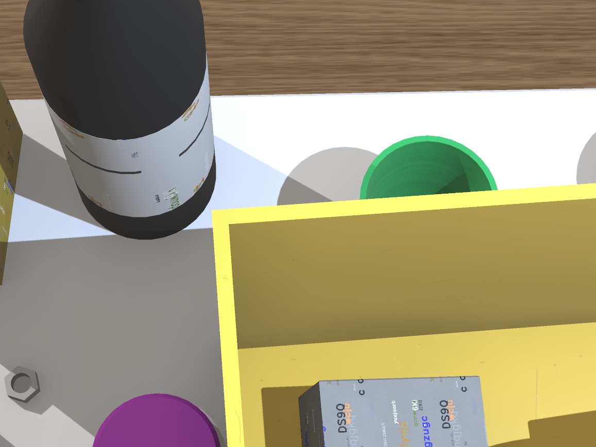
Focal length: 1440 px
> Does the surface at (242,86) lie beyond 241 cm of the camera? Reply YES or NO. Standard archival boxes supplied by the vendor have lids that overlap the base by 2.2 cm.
NO.
